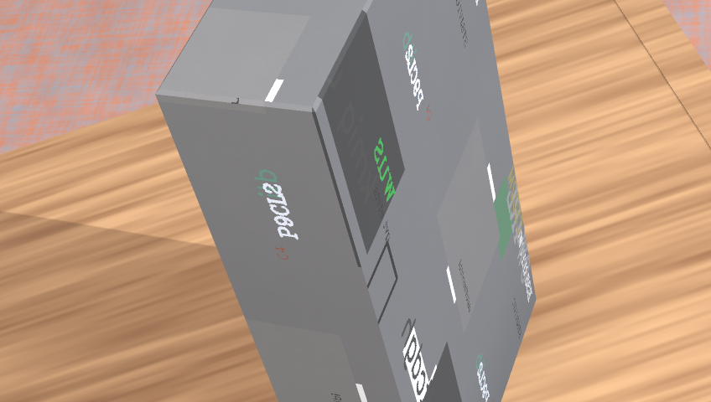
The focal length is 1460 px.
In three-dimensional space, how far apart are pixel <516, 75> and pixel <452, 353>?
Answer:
That's roughly 177 millimeters.
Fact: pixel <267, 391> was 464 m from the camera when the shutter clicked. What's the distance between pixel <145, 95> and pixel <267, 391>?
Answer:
Just about 643 millimeters.
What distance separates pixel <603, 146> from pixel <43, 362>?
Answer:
Roughly 205 millimeters.
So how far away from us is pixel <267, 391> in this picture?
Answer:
I think there's been a mix-up: it looks like 464 millimeters, not 464 m.
